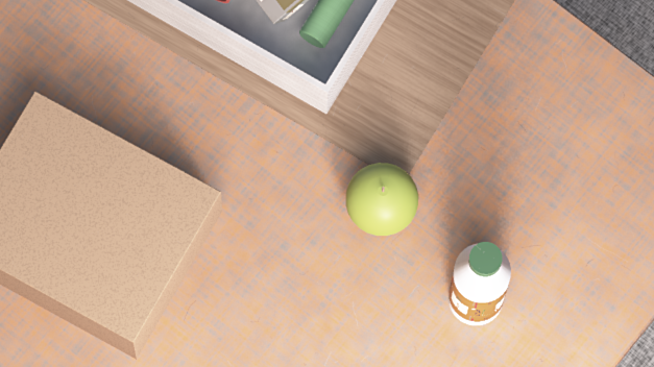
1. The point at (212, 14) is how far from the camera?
~344 centimetres
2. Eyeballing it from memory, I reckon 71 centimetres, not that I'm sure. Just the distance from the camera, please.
~344 centimetres
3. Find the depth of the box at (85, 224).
~331 centimetres
